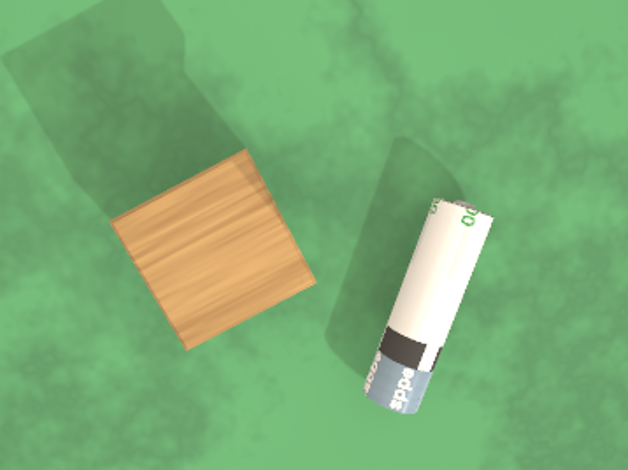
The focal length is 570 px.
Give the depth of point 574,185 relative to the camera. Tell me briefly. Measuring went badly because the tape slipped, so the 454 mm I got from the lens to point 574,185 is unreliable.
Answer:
Depth: 188 mm.
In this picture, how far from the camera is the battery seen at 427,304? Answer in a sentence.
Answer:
The depth is 169 mm.
